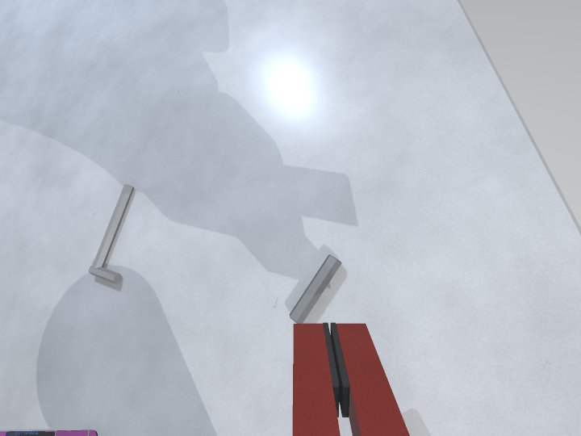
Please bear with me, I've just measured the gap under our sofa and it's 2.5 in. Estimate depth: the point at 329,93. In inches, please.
7.6

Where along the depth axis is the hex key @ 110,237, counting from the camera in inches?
8.6

